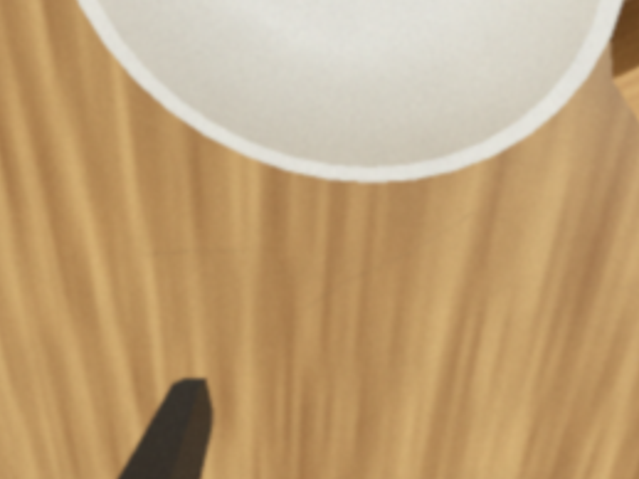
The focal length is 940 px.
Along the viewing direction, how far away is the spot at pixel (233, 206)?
Roughly 0.19 m
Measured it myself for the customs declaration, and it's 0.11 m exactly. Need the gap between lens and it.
0.11 m
